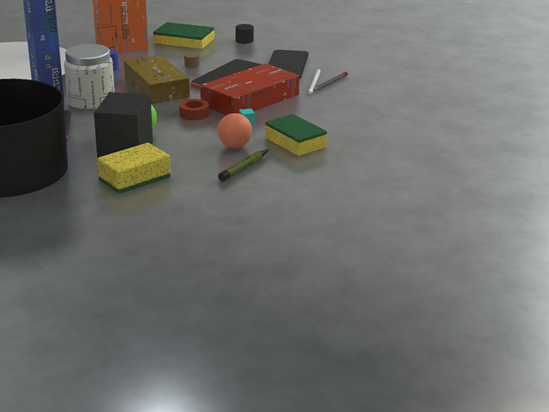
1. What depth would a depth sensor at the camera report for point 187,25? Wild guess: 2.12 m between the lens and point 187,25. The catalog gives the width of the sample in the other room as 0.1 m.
2.17 m
